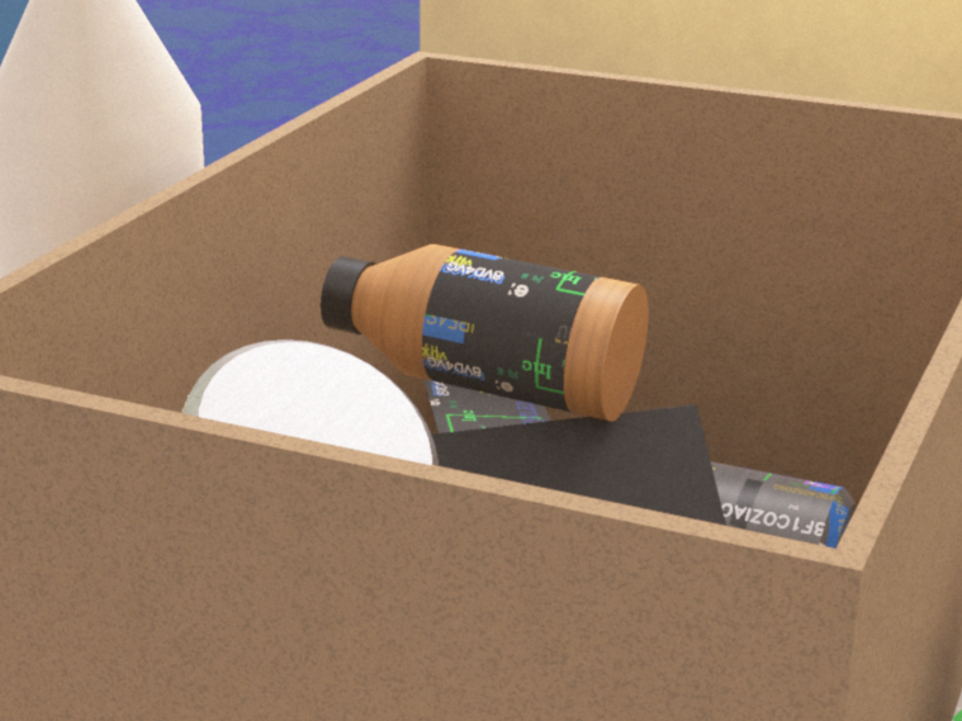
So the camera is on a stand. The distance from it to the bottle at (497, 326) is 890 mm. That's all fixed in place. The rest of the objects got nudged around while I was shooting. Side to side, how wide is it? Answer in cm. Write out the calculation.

Distance ≈ 89.0 cm (given)
Opposite edges: (468, 388), (497, 258)
Apparent size = √((497 − 468)² + (388 − 258)²) = 133 px
Focal length ≈ 1800 px
Physical size = distance × apparent size ÷ focal length = 89.0 × 133 ÷ 1800 = 6.6 cm
